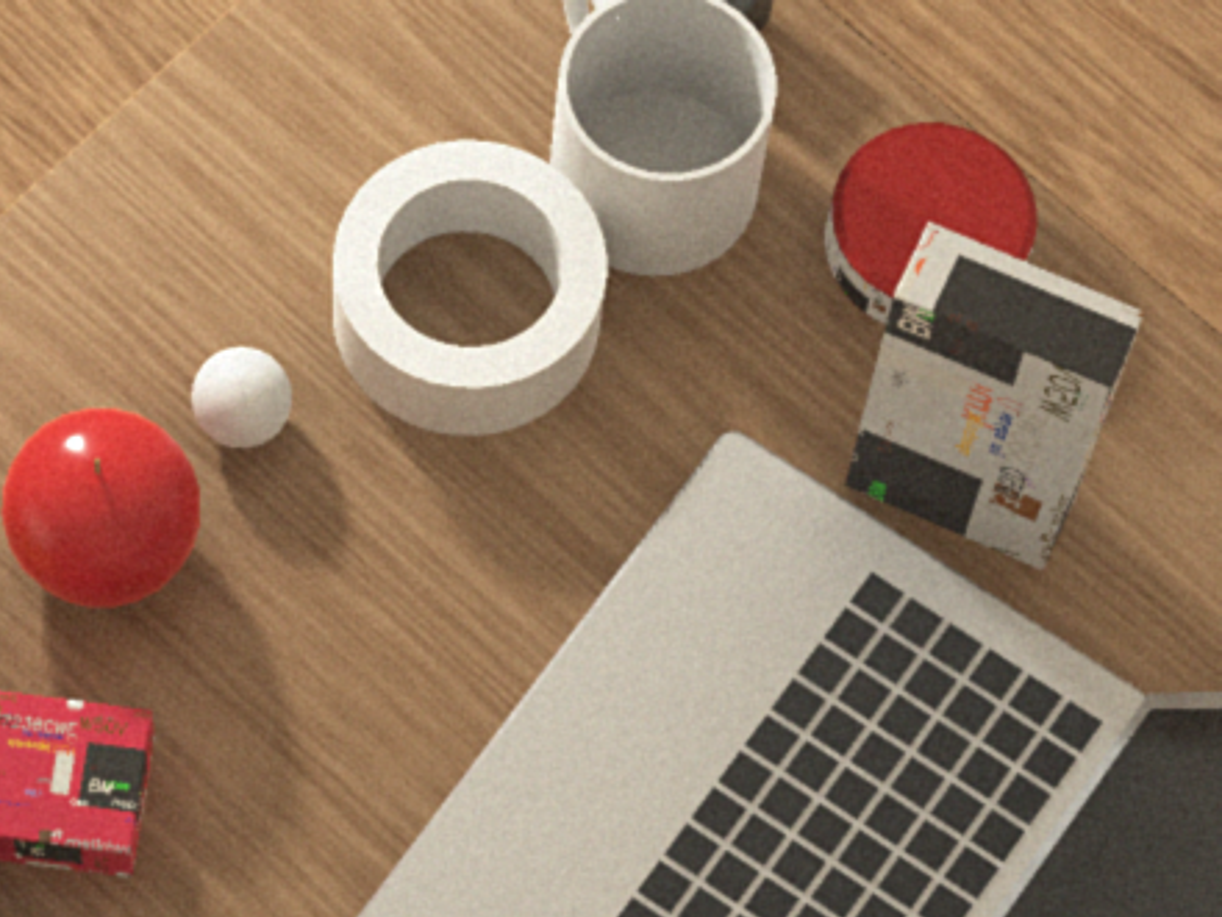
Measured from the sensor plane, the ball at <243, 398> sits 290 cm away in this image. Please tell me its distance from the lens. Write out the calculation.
Distance ≈ 290.0 cm, as given
No estimate is needed, so the answer is 290.0 cm.
